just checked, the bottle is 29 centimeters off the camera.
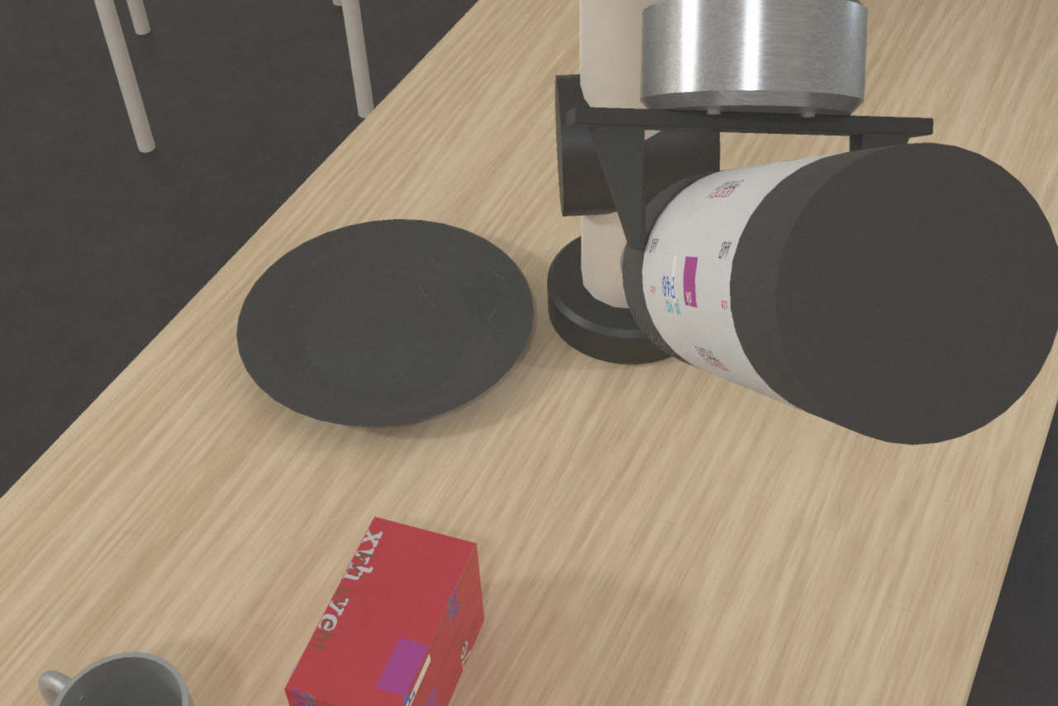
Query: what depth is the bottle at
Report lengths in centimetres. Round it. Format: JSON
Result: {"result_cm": 29}
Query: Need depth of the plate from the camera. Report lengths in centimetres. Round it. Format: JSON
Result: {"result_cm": 87}
